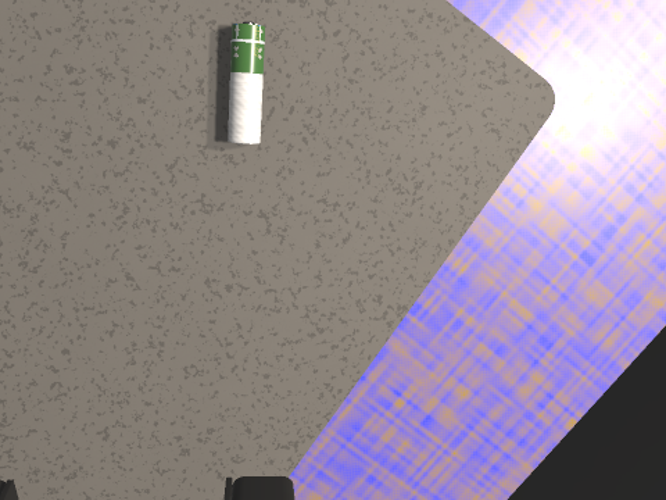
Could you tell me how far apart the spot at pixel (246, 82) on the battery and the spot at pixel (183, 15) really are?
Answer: 4cm
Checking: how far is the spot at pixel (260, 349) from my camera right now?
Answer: 33cm
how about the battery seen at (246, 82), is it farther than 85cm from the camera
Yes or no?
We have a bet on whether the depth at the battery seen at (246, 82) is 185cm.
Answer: No
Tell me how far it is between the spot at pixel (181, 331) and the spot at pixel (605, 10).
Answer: 25cm
